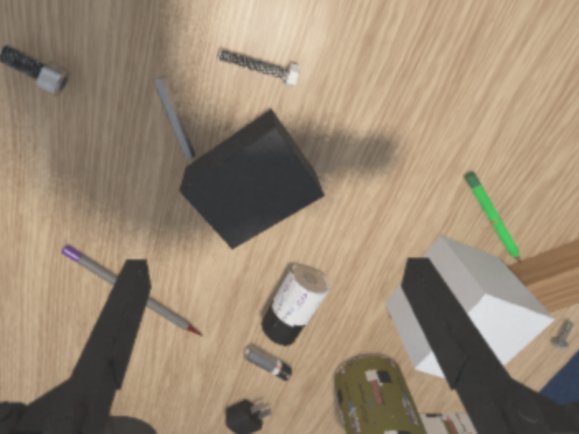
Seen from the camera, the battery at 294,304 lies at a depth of 31 cm.
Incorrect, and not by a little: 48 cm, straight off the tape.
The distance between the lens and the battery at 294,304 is 48 cm.
